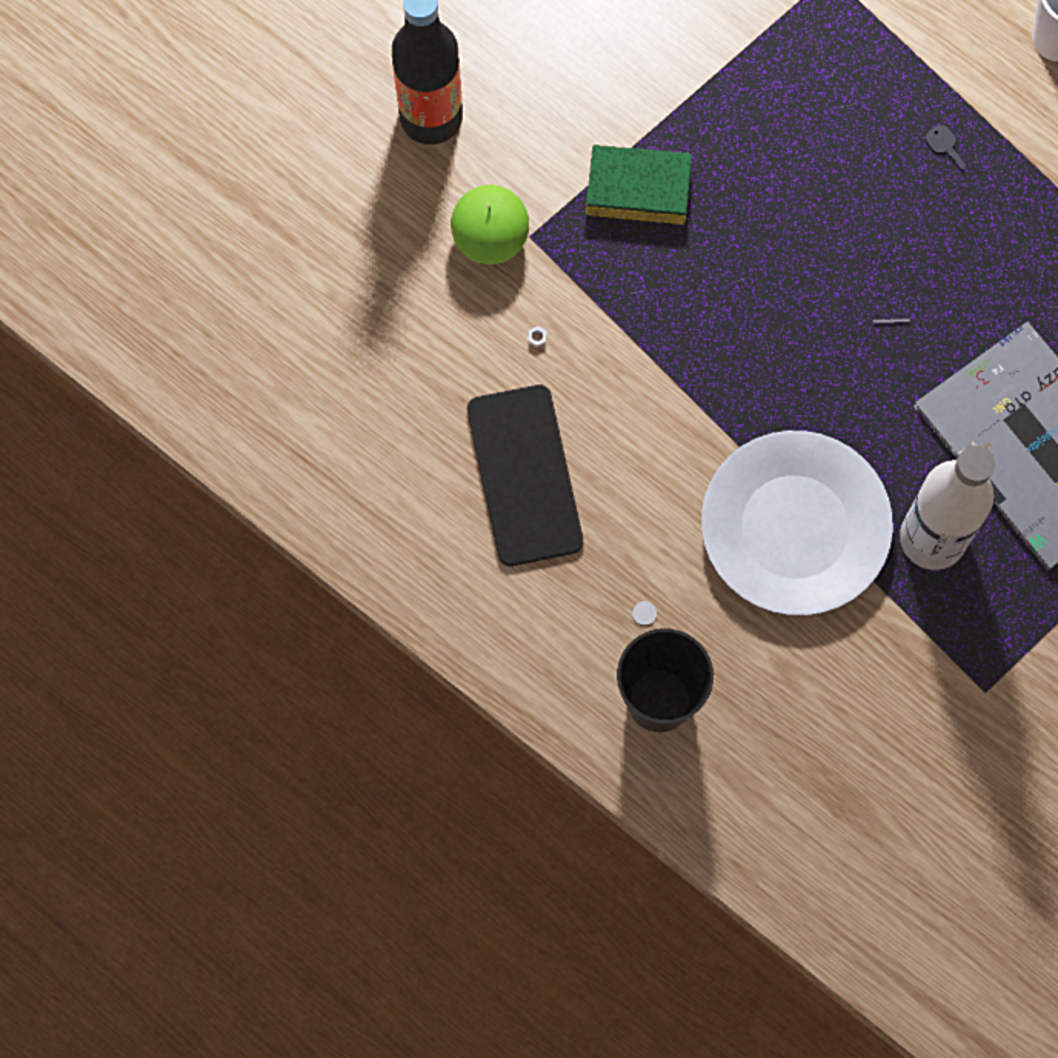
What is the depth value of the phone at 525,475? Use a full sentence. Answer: The range from the camera to the phone at 525,475 is 2.28 m.
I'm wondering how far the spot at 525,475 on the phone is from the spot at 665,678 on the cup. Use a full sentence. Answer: Taking depth into account, the spot at 665,678 on the cup and the spot at 525,475 on the phone are 0.22 m apart.
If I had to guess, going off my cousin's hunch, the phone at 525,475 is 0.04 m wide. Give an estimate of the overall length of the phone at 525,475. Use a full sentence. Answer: Along its longest axis, the phone at 525,475 measures 0.16 m.
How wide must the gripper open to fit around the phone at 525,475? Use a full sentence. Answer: For the phone at 525,475, the width is 0.08 m.
